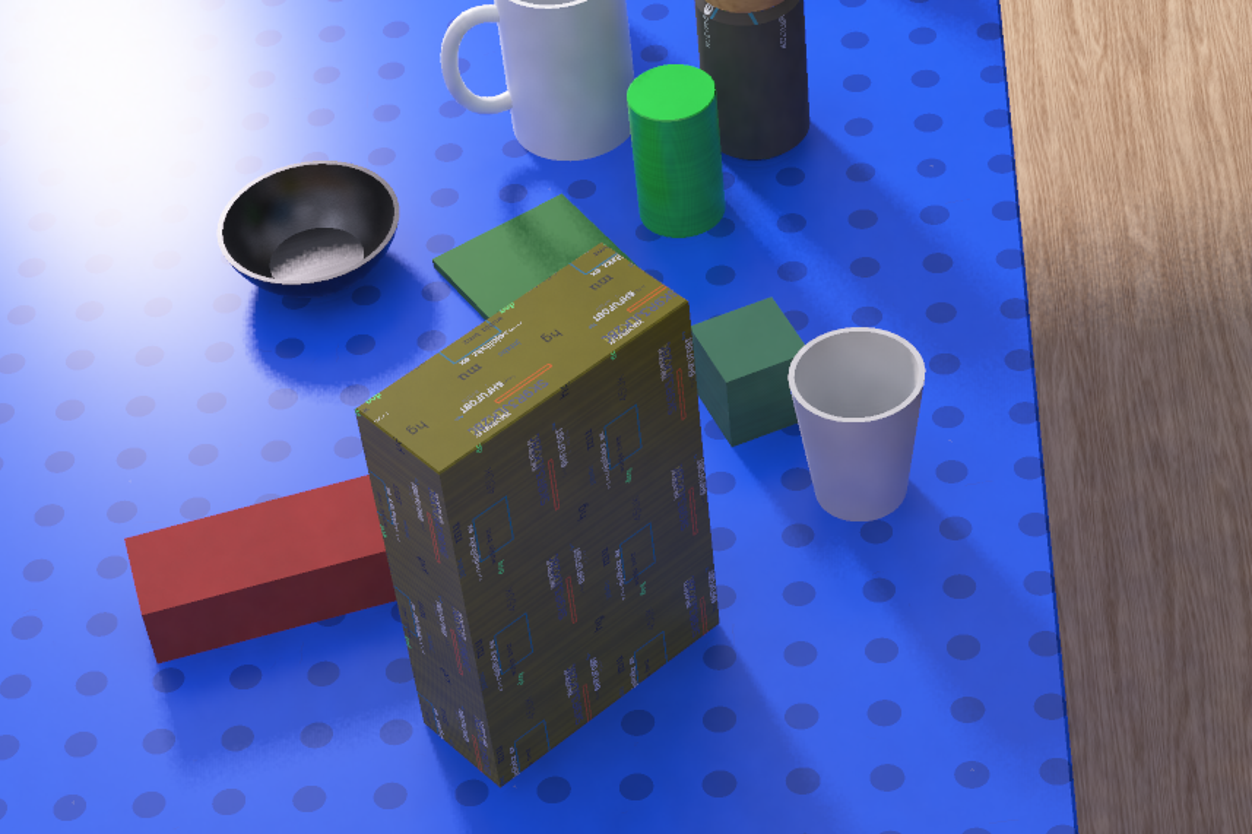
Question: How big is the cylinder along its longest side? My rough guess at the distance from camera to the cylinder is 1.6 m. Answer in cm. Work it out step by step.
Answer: Distance ≈ 165.2 cm
Edge pixels: (669, 64), (683, 237)
Size in pixels = √((683 - 669)² + (237 - 64)²) = 174 px
Focal length ≈ 2950 px
True size = distance × size in pixels / focal length = 165.2 × 174 / 2950 = 9.7 cm
